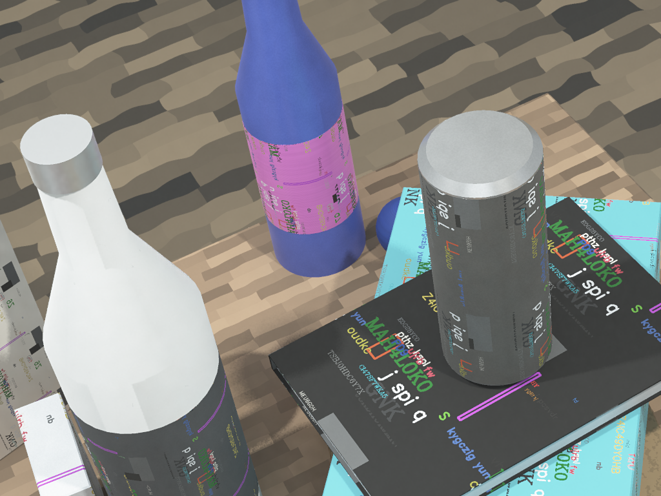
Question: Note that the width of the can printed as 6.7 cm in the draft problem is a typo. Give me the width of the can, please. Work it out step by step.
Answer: Depth ≈ 66.0 cm
Opposite edges: (429, 250), (547, 245)
Span in the image = √((547 − 429)² + (250 − 245)²) = 118 px
Focal length ≈ 1500 px
True span = depth × span in the image / focal length = 66.0 × 118 / 1500 = 5.2 cm
